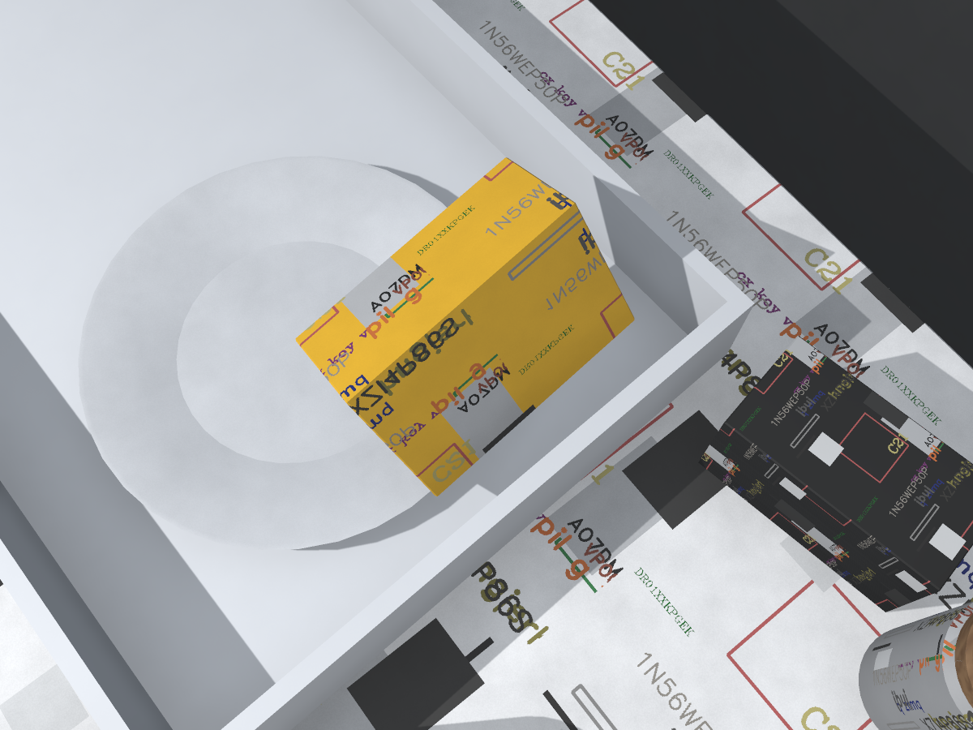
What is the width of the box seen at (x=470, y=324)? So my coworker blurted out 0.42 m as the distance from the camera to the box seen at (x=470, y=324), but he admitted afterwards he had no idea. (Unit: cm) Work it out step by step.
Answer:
Distance ≈ 50.8 cm
Opposite edges: (363, 420), (587, 226)
Apparent span = √((587 − 363)² + (420 − 226)²) = 296 px
Focal length ≈ 1000 px
Actual span = distance × apparent span / focal length = 50.8 × 296 / 1000 = 15.0 cm
